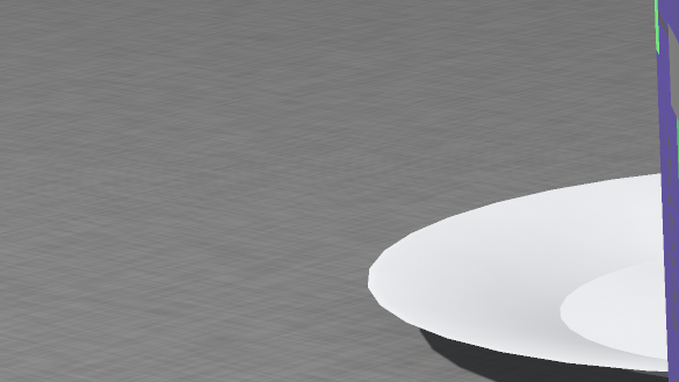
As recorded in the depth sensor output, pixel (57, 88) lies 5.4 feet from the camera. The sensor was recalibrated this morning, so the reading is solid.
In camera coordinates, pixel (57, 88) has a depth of 5.4 feet.
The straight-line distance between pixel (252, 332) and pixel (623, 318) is 0.4 feet.
